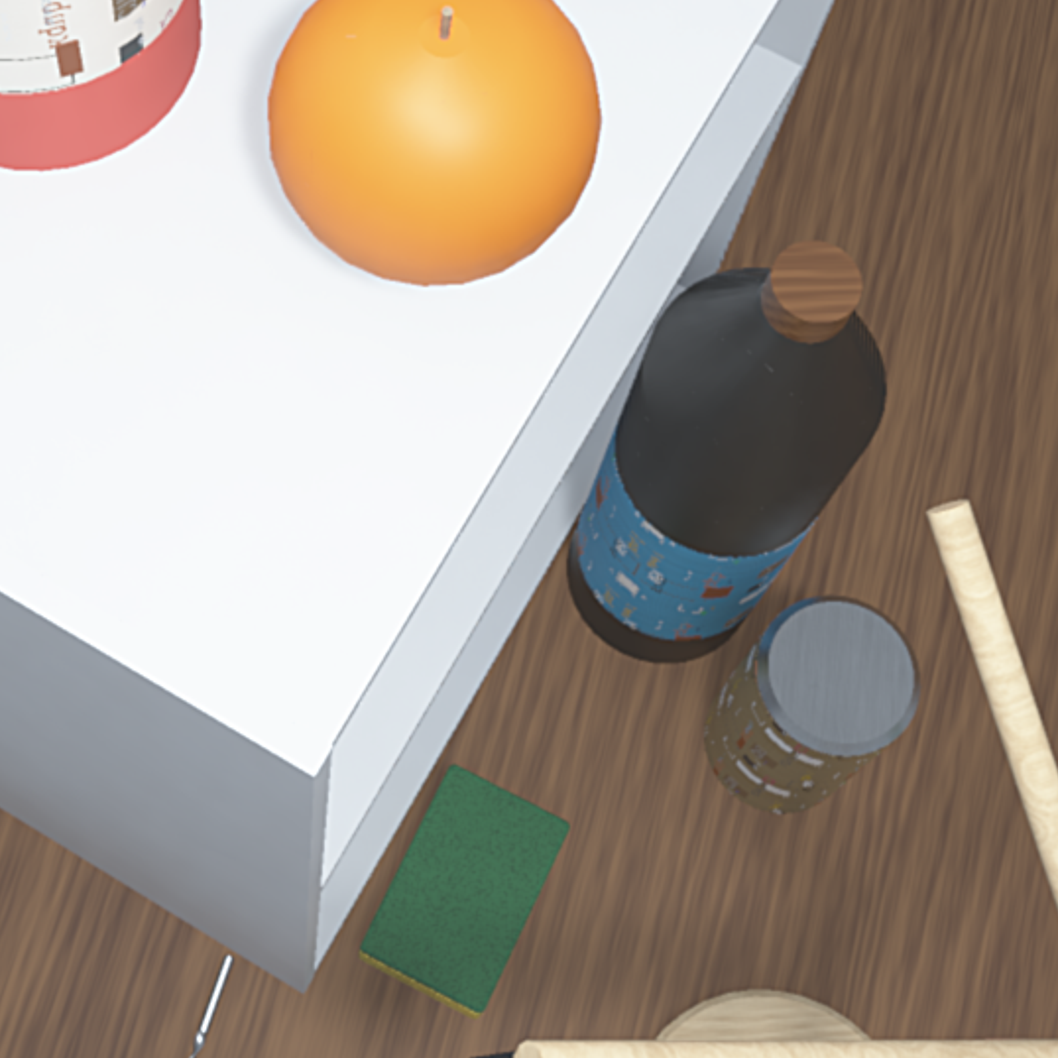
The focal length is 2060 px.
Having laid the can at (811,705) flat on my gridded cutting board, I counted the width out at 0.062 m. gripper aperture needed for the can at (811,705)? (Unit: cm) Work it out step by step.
True size = 6.2 cm (your figure)
There's nothing to calculate: the width is 6.2 cm.
